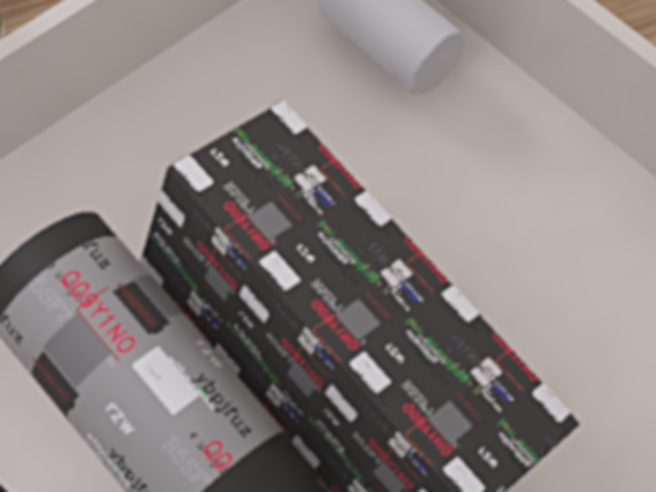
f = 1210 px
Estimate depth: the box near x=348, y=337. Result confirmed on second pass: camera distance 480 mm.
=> 480 mm
